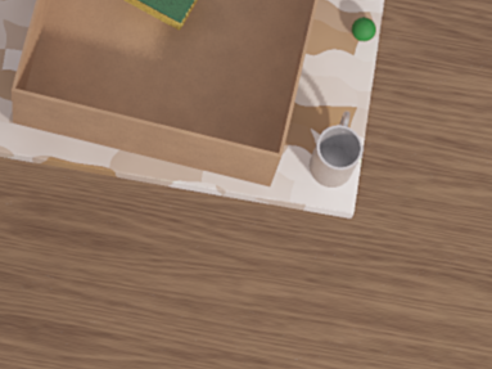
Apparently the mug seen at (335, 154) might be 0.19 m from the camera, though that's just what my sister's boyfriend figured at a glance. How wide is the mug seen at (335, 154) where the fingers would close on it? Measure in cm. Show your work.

Distance ≈ 332.1 cm
Endpoints: (319, 140), (359, 160)
Apparent span = √((359 - 319)² + (160 - 140)²) = 45 px
Focal length ≈ 2210 px
Real span = distance · apparent span / focal length = 332.1 · 45 / 2210 = 6.8 cm
